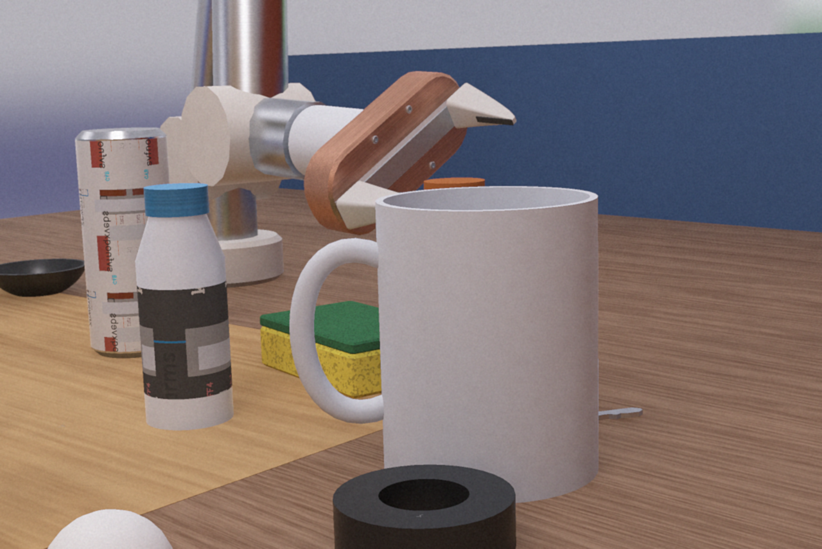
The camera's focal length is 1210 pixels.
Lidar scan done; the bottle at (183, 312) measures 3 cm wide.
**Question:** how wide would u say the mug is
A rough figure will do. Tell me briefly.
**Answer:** Measured across, the mug comes to 9 cm.

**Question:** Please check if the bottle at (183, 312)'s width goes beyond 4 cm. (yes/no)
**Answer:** no

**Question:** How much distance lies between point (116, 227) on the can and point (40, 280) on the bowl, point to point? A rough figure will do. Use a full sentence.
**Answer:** The vector from point (116, 227) on the can to point (40, 280) on the bowl has a length of 17 cm.

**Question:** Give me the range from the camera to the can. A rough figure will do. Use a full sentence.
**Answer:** In camera coordinates, the can has a depth of 50 cm.

